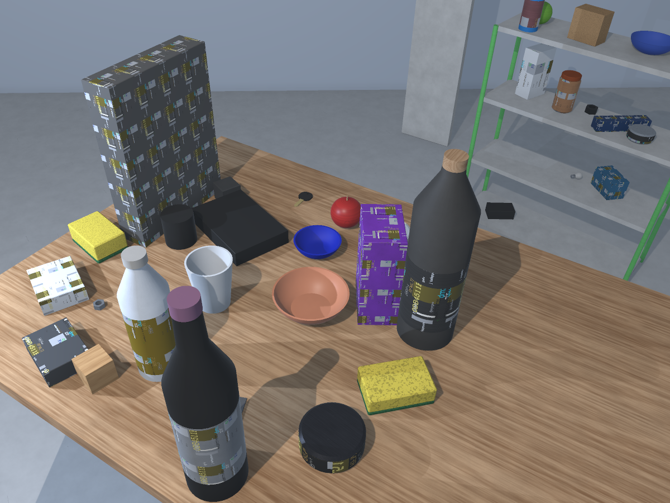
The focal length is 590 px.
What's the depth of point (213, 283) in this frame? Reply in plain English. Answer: 87.9 cm or so.
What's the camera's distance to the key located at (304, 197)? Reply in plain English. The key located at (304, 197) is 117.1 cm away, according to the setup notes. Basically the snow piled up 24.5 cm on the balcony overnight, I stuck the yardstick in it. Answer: 117.1 cm.
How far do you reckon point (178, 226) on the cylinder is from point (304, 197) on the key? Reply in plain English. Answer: 26.9 cm
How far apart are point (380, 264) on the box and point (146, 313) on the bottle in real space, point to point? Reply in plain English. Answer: It comes to 32.2 cm.
